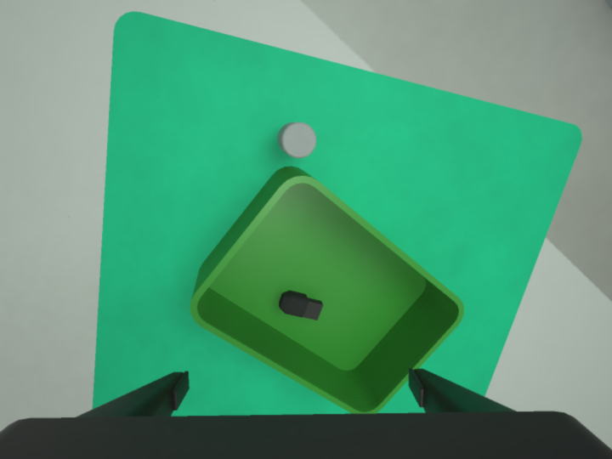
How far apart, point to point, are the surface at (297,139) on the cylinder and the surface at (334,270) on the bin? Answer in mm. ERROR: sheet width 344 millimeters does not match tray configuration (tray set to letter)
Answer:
They're about 128 millimeters apart.
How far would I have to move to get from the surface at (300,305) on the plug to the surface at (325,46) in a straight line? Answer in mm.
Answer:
I get 212 millimeters.
